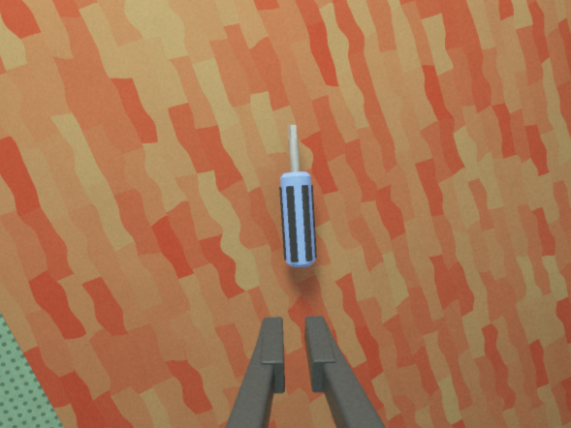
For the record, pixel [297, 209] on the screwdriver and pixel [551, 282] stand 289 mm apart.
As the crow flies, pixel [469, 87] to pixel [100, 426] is 424 mm.
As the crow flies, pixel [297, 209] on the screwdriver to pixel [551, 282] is 289 mm.
